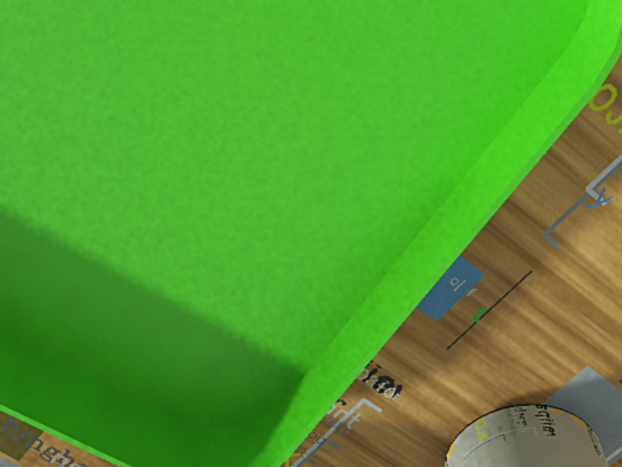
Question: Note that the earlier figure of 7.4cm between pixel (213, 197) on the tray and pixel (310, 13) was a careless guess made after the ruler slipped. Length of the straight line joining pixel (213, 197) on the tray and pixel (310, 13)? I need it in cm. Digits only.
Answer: 6

